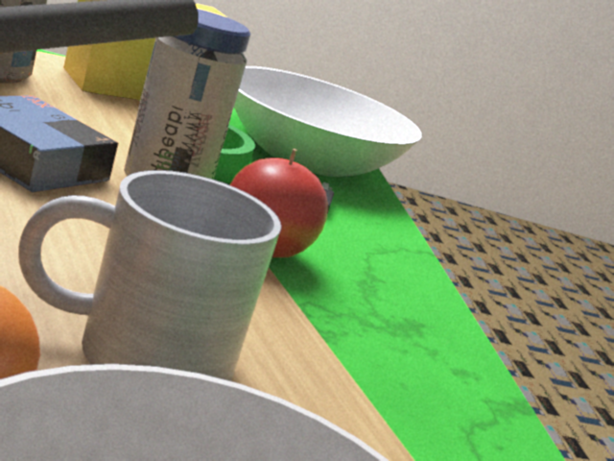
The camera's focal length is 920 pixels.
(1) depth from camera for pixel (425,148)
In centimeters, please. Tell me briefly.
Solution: The depth of pixel (425,148) is 397.2 cm.
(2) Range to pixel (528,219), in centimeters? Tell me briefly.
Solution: The depth at pixel (528,219) is 412.6 cm.
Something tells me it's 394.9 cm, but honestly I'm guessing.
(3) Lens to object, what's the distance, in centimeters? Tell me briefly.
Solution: The distance between the lens and pixel (528,219) is 412.6 cm.
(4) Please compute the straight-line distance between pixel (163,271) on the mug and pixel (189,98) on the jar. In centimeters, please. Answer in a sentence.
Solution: Pixel (163,271) on the mug and pixel (189,98) on the jar are 23.1 cm apart.
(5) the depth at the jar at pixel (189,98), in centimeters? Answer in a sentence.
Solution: Seen from the camera, the jar at pixel (189,98) lies at a depth of 59.2 cm.
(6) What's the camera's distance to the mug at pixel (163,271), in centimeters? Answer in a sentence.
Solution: The mug at pixel (163,271) is at a depth of 38.5 cm.
